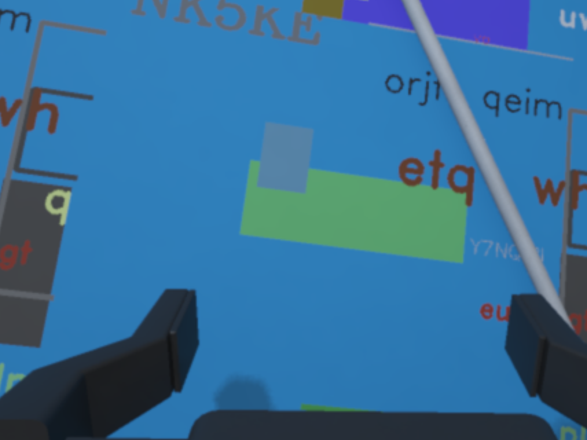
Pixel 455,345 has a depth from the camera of 21 cm.
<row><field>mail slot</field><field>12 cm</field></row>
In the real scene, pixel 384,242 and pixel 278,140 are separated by 6 cm, point to point.
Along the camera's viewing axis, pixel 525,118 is 22 cm out.
